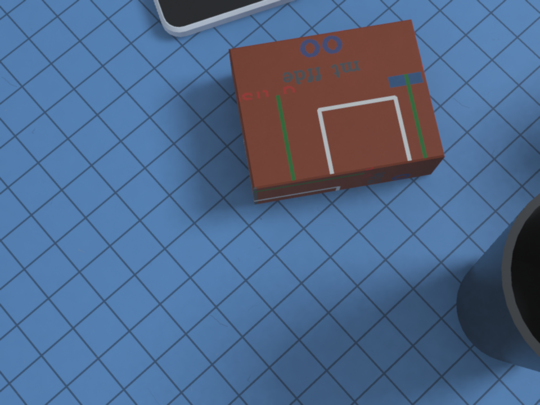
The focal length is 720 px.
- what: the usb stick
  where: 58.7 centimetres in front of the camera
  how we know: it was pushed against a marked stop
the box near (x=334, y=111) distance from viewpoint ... 32.1 centimetres
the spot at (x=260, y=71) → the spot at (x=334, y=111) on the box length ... 3.9 centimetres
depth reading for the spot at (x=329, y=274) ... 33.4 centimetres
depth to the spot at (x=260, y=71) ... 32.5 centimetres
